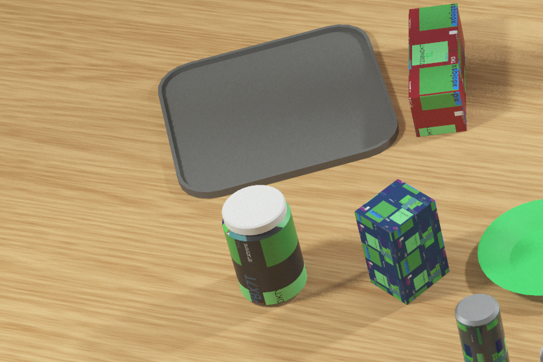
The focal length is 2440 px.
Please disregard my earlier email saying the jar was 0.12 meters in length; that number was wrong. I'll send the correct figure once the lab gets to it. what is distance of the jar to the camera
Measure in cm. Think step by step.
Actual size ≈ 15.3 cm
Opposite edges: (247, 186), (280, 302)
Size in the image = sqrt((280 - 247)^2 + (302 - 186)^2) = 121 px
Depth = focal length * actual size / size in the image = 2440 * 15.3 / 121 = 308.5 cm
